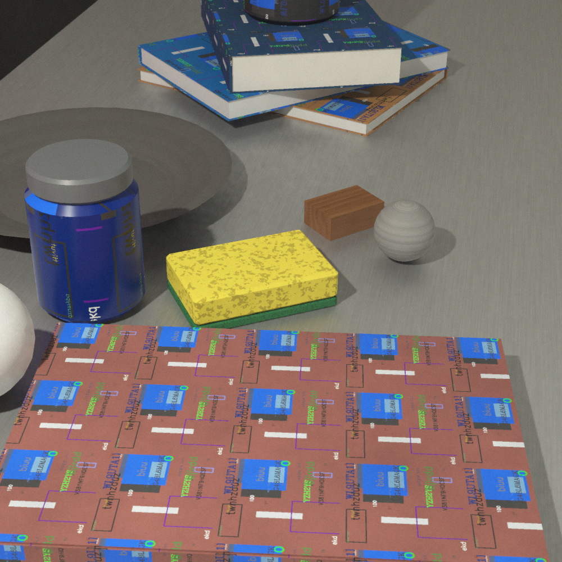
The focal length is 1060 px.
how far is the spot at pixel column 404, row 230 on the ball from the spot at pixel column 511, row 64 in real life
41.5 cm
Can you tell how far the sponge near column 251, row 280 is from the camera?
About 62.5 cm.
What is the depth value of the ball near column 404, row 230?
Its depth is about 66.9 cm.
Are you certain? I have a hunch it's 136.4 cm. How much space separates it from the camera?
Roughly 66.9 cm.
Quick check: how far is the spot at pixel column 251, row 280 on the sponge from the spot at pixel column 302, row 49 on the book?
I get 30.4 cm.
